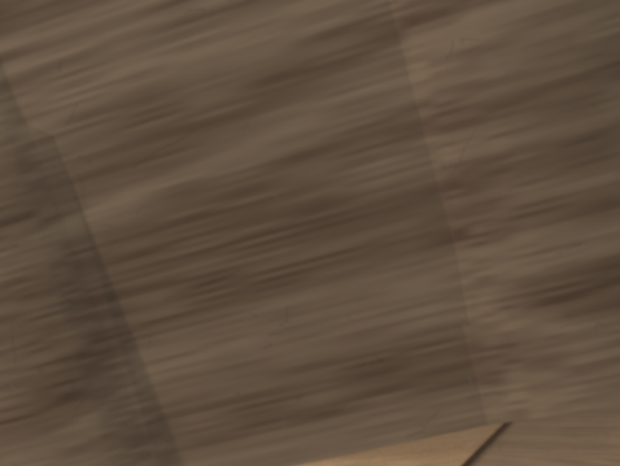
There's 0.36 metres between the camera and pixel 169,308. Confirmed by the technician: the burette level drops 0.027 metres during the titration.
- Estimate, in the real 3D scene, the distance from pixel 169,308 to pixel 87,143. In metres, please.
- ~0.038 metres.
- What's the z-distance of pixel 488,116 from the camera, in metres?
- ~0.325 metres.
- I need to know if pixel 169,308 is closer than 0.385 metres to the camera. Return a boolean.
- True
